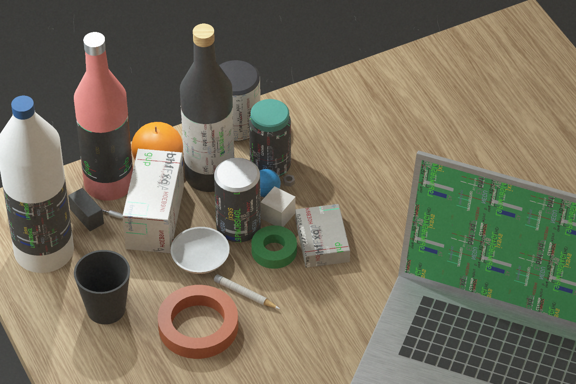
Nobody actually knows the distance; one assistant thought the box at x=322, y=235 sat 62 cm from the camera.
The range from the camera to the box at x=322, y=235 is 287 cm.
